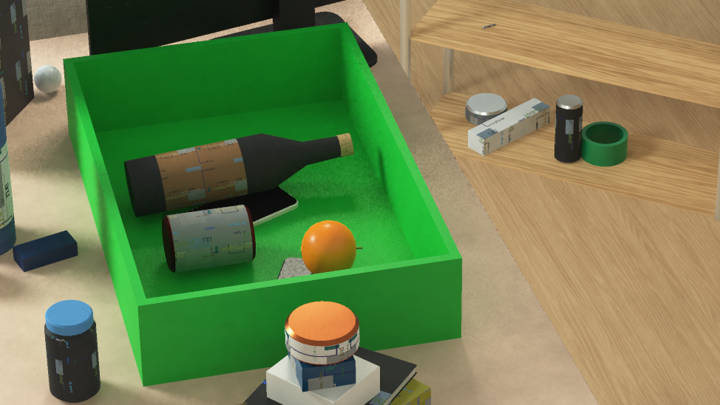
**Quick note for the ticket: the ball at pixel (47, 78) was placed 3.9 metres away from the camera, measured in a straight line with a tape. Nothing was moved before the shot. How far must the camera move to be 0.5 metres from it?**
That comes to 3.4 metres.

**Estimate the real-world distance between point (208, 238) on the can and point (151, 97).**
0.39 metres

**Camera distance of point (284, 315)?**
3.33 metres.

